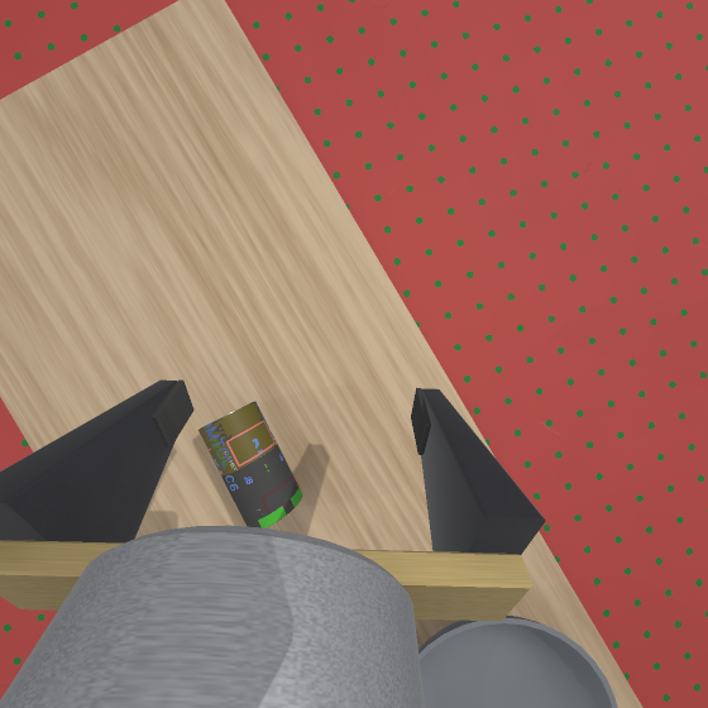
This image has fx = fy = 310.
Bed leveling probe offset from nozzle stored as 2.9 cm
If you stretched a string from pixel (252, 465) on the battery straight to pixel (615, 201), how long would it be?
27.2 cm.
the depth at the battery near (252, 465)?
15.8 cm.
